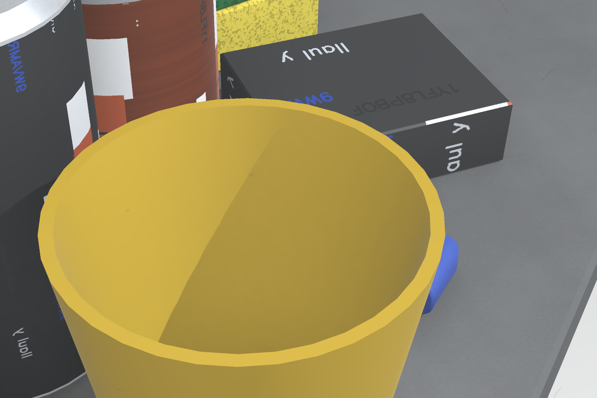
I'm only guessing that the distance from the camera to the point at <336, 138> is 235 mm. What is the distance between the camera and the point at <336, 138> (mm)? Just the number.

243

